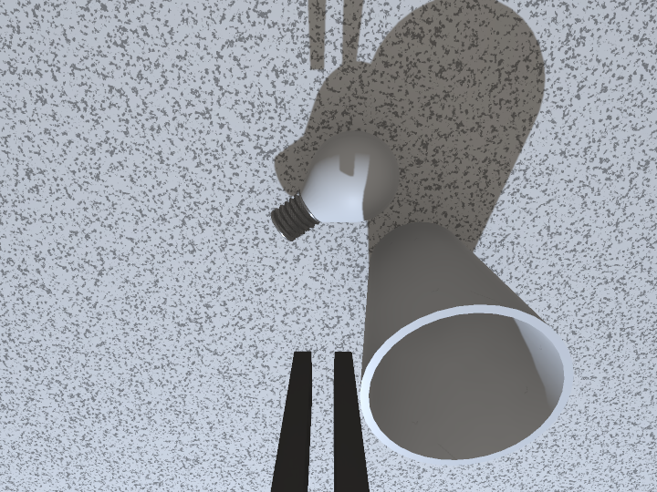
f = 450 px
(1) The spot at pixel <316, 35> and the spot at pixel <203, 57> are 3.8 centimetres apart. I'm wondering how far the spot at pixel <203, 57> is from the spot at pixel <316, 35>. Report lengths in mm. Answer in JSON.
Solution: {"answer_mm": 38}
